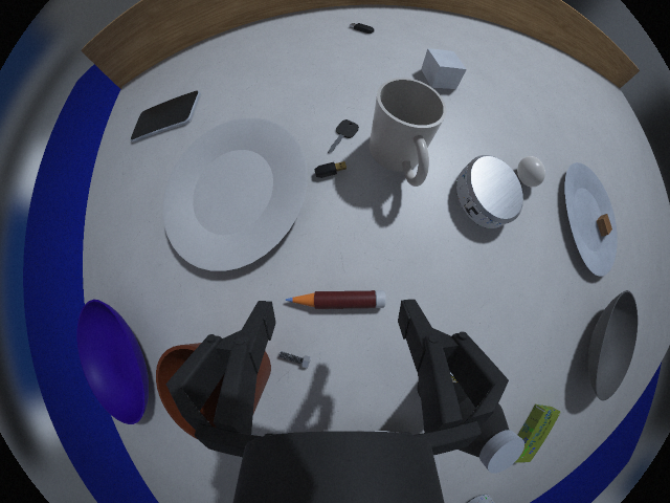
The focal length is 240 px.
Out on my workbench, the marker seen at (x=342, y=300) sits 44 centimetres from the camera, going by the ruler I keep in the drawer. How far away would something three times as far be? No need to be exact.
That comes to 132 centimetres.
